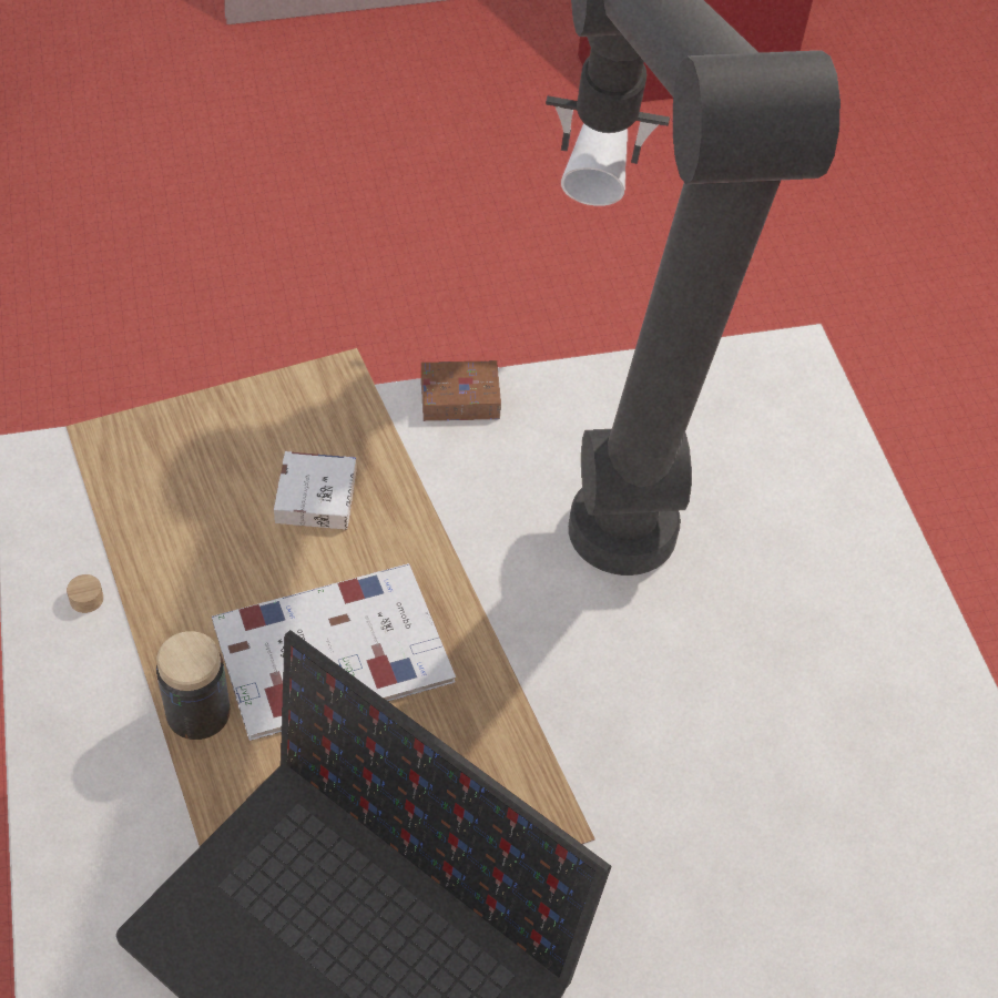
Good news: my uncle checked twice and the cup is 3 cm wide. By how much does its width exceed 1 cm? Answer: 2 cm
